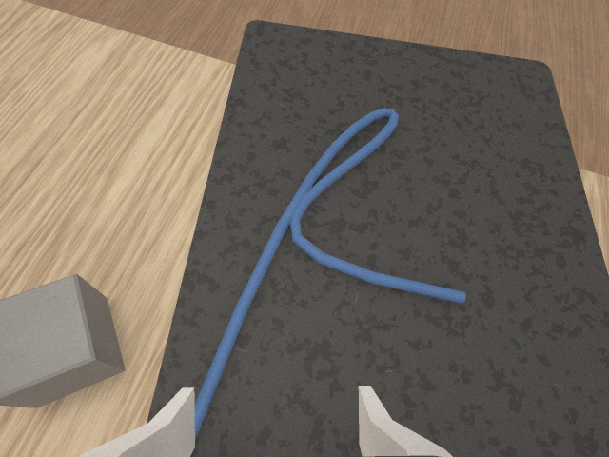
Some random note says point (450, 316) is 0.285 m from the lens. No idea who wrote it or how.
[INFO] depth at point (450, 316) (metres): 0.214
